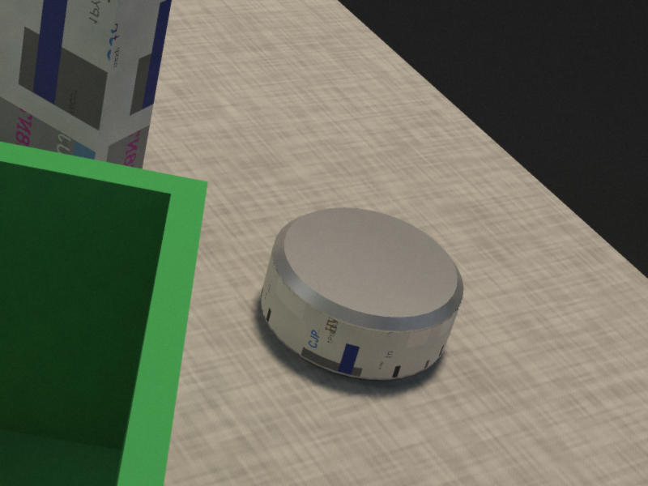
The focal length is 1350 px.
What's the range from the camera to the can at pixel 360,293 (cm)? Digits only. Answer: 56
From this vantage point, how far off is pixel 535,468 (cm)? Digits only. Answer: 55
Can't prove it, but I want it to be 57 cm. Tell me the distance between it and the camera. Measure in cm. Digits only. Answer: 55
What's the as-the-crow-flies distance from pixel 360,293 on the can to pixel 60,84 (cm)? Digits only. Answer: 15
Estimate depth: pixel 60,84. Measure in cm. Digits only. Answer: 56
